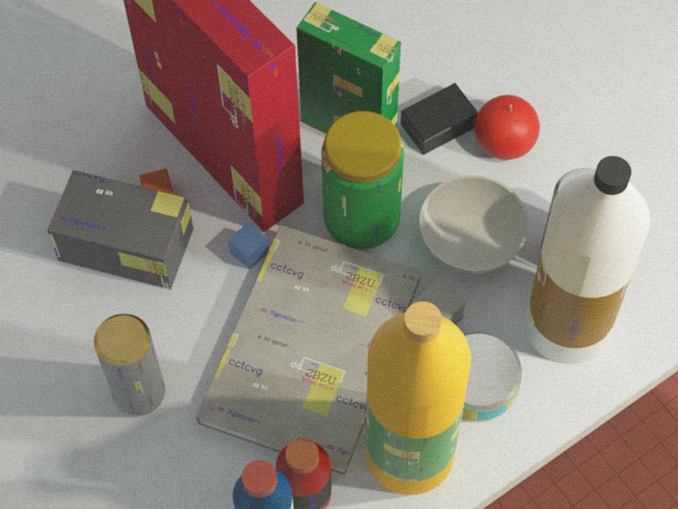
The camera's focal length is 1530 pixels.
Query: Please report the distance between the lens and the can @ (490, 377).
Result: Around 1.5 meters.
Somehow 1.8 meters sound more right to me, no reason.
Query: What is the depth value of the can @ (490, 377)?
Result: Around 1.5 meters.
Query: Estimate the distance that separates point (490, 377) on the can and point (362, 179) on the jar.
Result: Around 0.2 meters.
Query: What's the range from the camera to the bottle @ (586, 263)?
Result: Around 1.4 meters.
